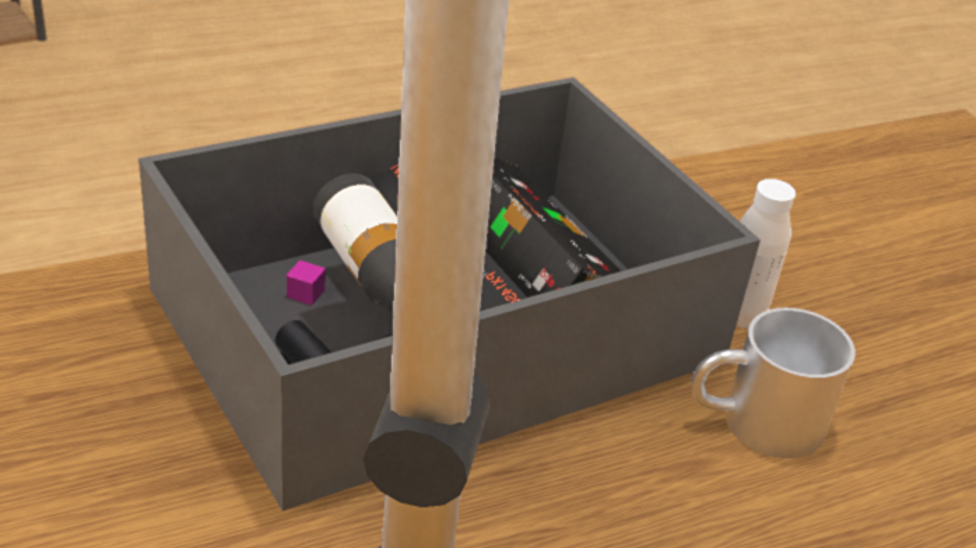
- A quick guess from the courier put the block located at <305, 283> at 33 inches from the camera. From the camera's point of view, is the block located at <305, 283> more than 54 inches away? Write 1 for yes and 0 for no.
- 0
